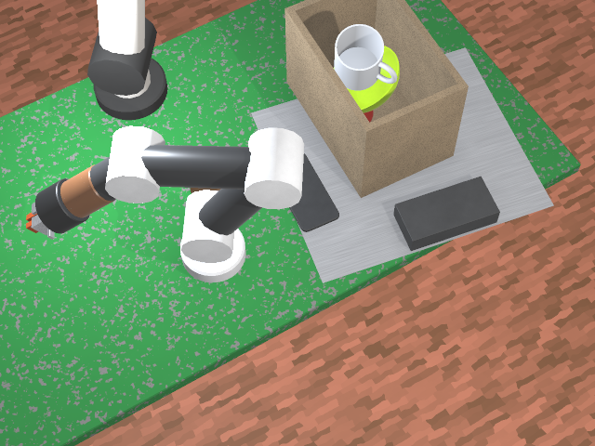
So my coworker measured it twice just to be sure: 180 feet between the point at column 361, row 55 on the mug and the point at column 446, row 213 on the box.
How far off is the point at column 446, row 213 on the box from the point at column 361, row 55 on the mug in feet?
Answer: I think there's been a mix-up: it looks like 1.1 feet, not 180 feet.
